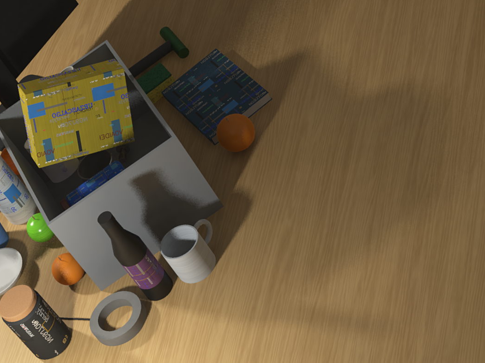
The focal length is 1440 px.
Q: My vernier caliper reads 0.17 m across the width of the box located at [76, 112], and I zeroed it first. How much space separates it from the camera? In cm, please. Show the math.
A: Real size ≈ 17.0 cm (your figure)
Endpoints: (26, 126), (128, 99)
Size in pixels = sqrt((128 - 26)^2 + (126 - 99)^2) = 106 px
Distance = focal length * real size / size in pixels = 1440 * 17.0 / 106 = 230.9 cm
